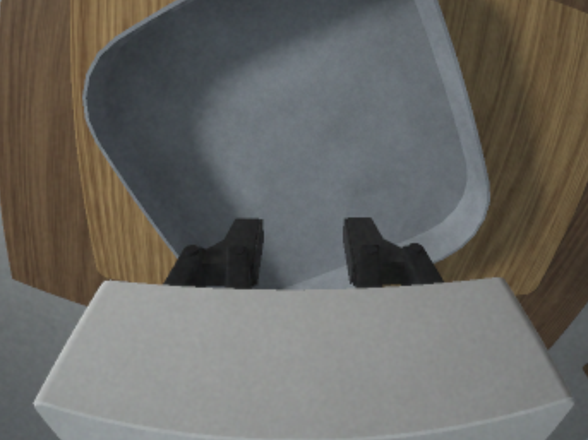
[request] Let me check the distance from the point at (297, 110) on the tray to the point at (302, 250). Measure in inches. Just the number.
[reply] 4.2
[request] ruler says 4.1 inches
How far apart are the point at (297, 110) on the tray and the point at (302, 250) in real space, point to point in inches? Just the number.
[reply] 4.1
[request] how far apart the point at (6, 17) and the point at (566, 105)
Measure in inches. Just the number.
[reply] 15.6
